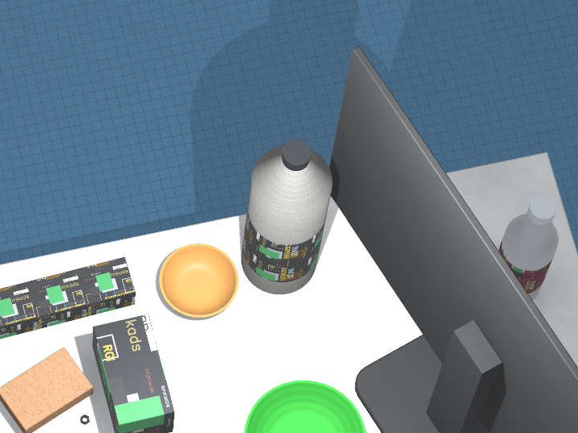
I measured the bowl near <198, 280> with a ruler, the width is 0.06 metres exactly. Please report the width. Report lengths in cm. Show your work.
True size ~ 6.0 cm (given)
No estimate is needed, so the answer is 6.0 cm.
